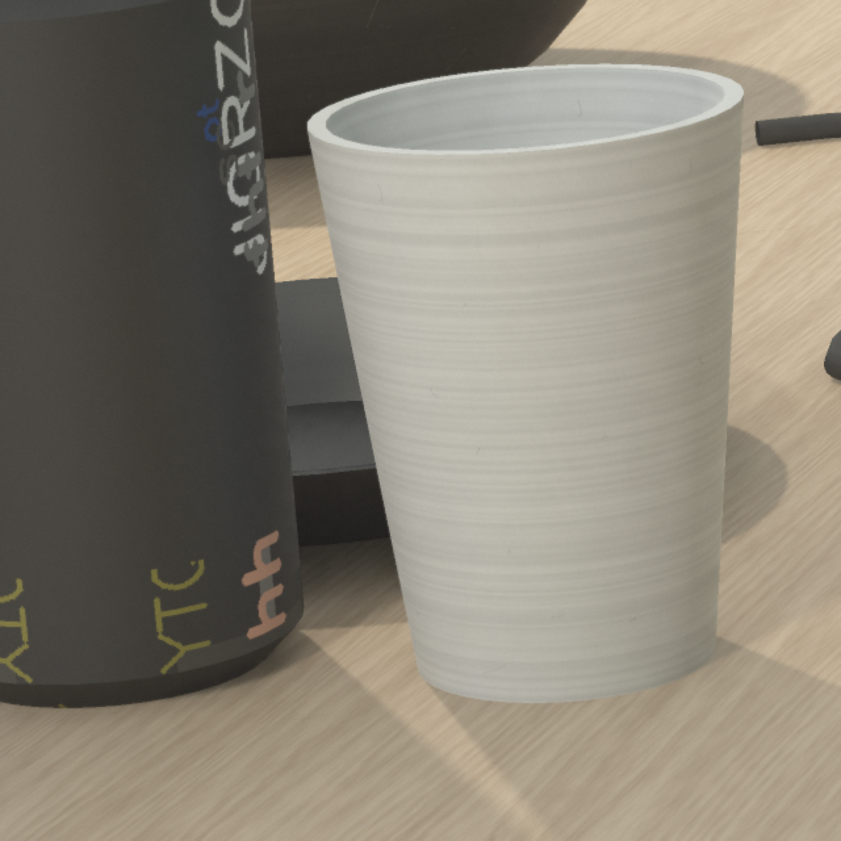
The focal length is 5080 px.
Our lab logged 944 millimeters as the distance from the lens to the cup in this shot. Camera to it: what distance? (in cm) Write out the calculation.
Depth = 94.4 cm (given)
No estimate is needed, so the answer is 94.4 cm.
